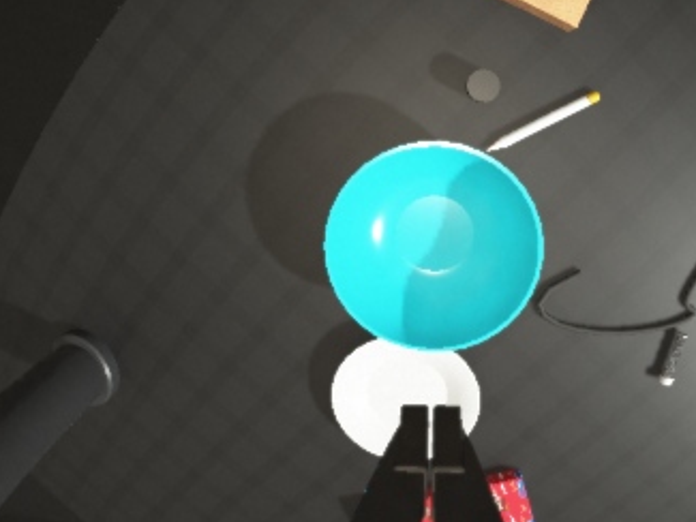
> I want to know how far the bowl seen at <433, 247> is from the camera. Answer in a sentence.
The distance between the lens and the bowl seen at <433, 247> is 45.7 cm.
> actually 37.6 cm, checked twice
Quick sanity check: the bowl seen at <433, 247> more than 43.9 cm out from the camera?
No.
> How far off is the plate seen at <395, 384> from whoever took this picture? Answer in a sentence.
Relative to the camera, the plate seen at <395, 384> sits at a depth of 41.3 cm.
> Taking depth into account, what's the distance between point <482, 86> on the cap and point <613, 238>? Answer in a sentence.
A straight line from point <482, 86> on the cap to point <613, 238> would be 14.7 cm long.
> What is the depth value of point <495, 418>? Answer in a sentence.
Point <495, 418> sits 41.2 cm from the camera.
